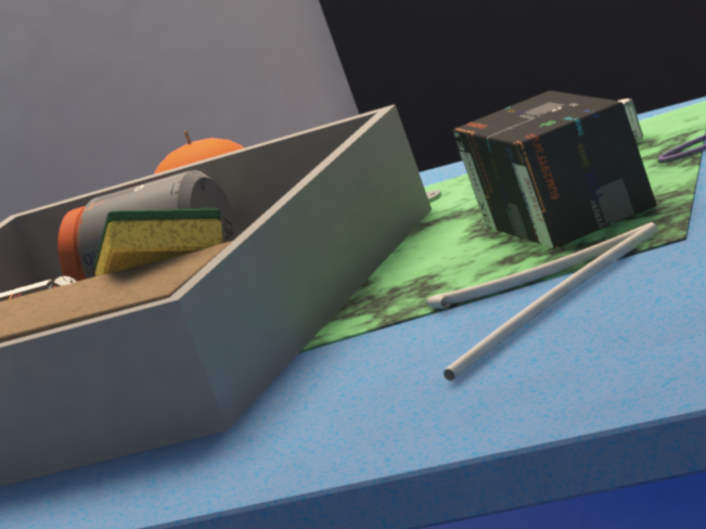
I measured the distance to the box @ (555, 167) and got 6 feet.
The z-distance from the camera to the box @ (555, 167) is 6 feet.
